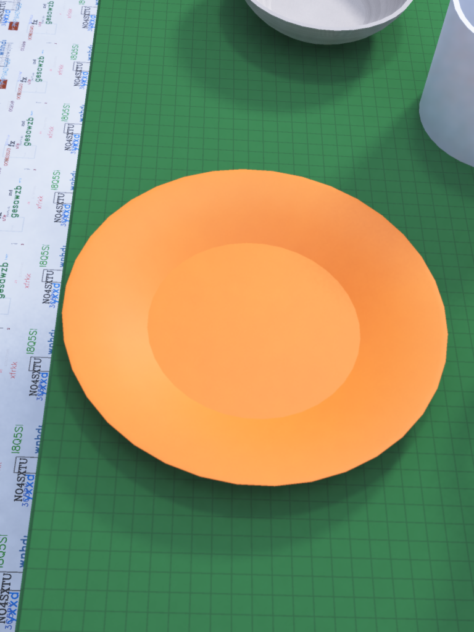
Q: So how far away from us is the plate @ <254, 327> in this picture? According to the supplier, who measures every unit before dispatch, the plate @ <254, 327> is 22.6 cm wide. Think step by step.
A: Actual span ≈ 22.6 cm, as given
Opposite edges: (62, 315), (447, 339)
Apparent span = √((447 - 62)² + (339 - 315)²) = 386 px
Focal length ≈ 980 px
Distance = focal length · actual span / apparent span = 980 · 22.6 / 386 = 57.4 cm
